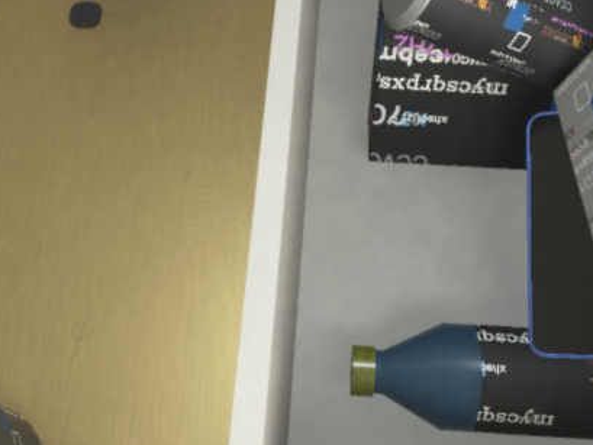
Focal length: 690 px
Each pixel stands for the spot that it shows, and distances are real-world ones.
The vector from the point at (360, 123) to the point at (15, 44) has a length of 28.5 cm.
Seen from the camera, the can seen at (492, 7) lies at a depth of 33.8 cm.
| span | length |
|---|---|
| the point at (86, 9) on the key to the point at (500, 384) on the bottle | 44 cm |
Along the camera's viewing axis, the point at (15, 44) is 57.2 cm out.
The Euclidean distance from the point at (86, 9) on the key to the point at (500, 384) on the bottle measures 44 cm.
